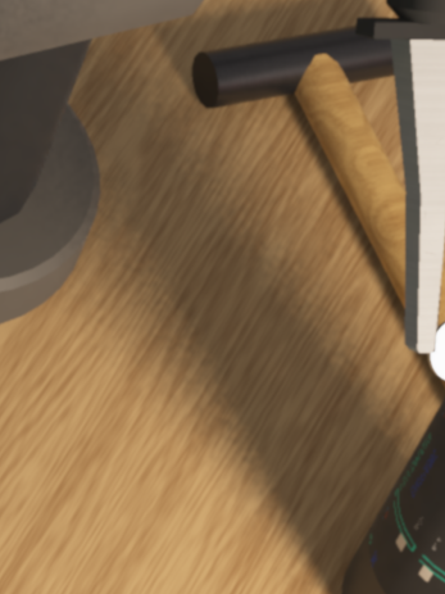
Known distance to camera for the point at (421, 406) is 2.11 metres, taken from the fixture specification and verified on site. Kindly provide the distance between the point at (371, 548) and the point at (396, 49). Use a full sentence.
Measured point to point, the point at (371, 548) and the point at (396, 49) are 0.46 metres apart.
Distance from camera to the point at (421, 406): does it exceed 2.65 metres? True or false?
false
